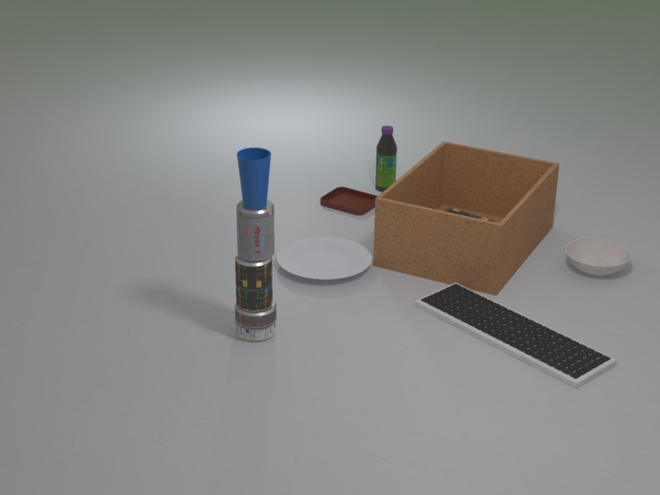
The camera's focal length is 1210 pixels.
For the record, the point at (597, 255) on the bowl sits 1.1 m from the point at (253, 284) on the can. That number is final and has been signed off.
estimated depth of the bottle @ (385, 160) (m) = 3.9
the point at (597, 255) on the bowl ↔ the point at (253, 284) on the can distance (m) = 1.1
